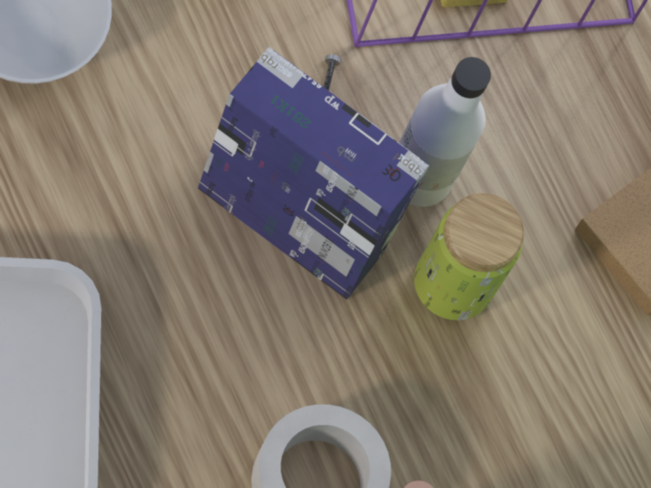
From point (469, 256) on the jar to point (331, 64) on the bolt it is 0.27 m.
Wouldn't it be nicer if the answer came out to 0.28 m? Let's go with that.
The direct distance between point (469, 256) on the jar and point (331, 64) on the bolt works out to 0.27 m.
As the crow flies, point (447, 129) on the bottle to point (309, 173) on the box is 0.13 m.
